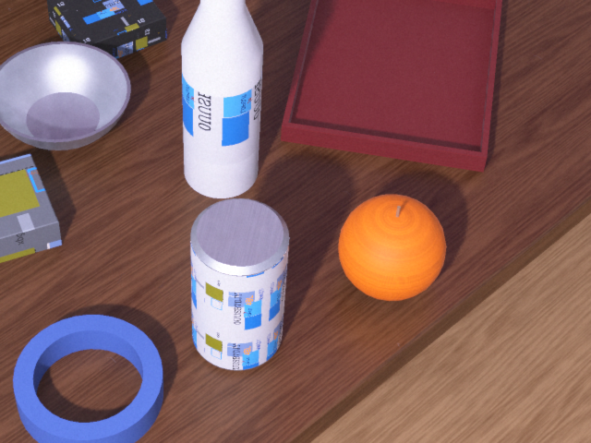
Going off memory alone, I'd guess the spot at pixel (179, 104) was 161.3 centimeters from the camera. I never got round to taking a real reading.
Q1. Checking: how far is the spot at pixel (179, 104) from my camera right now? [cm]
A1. 113.2 centimeters.

